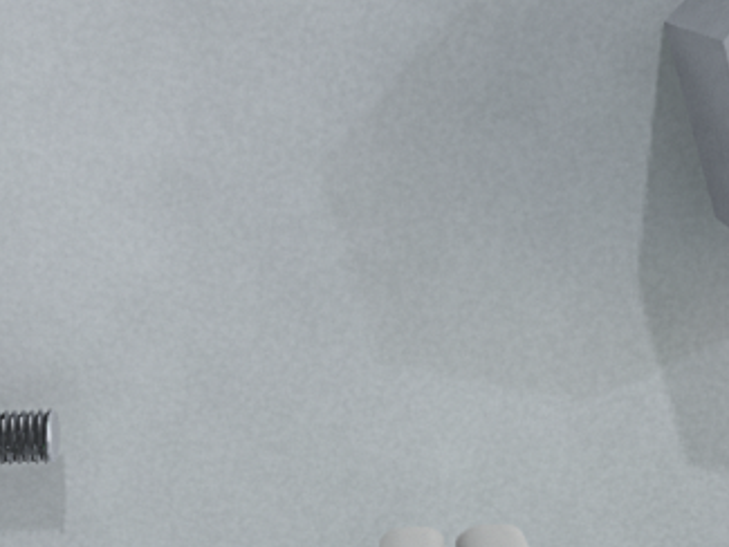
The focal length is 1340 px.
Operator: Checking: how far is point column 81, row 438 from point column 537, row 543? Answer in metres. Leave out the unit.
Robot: 0.054
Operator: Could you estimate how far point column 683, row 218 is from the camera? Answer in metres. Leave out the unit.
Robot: 0.149
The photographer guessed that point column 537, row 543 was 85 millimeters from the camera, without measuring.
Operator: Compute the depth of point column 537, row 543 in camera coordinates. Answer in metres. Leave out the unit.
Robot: 0.158
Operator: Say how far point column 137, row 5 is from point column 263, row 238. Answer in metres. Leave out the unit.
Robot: 0.028
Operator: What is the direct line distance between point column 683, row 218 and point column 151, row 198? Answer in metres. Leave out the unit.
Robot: 0.058
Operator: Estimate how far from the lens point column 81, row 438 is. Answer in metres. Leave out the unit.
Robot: 0.152
